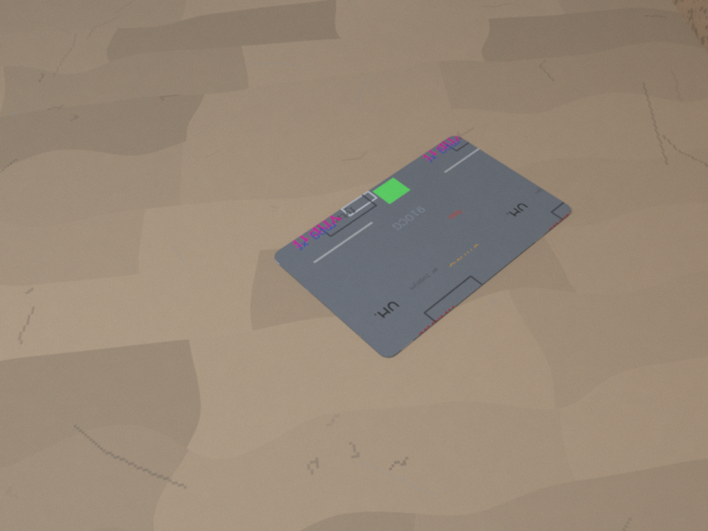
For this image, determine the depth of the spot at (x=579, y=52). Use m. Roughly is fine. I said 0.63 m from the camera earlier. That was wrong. 0.3
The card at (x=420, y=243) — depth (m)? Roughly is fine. 0.24
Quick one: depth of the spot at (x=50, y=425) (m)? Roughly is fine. 0.2
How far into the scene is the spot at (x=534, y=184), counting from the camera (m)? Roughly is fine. 0.25
